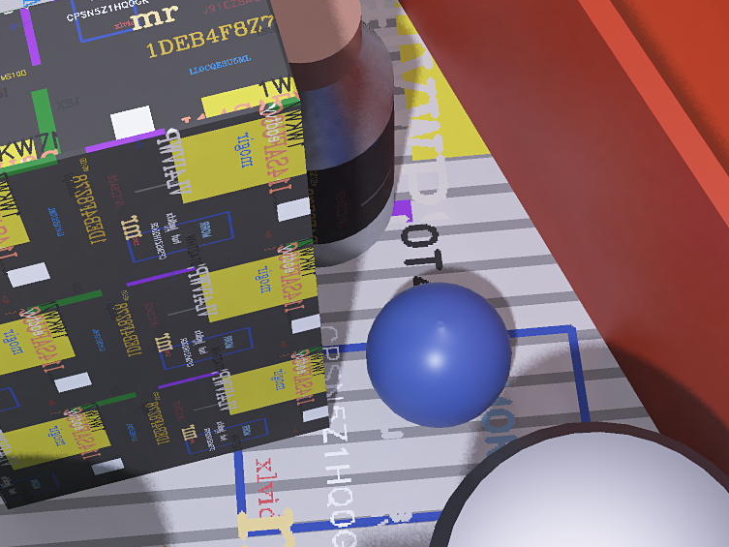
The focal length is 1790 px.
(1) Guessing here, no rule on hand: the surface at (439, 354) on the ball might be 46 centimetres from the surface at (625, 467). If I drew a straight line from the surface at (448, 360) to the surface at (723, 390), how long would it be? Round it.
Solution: 7 centimetres.
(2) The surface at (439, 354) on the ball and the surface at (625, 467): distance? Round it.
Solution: 10 centimetres.
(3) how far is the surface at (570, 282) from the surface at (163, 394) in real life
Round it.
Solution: 13 centimetres.
